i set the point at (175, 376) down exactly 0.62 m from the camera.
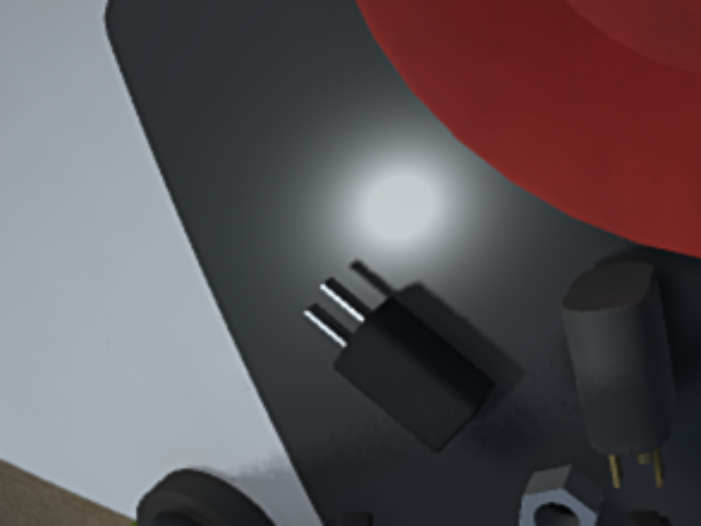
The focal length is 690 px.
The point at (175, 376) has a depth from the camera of 0.62 m.
